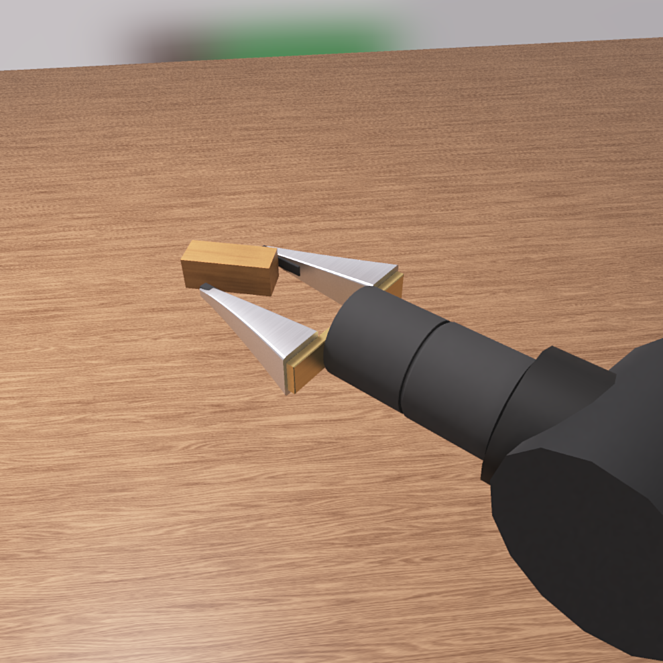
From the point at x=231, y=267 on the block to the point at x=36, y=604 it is 1098 millimetres.
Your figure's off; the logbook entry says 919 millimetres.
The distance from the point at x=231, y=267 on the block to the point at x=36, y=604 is 919 millimetres.
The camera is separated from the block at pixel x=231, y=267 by 348 millimetres.
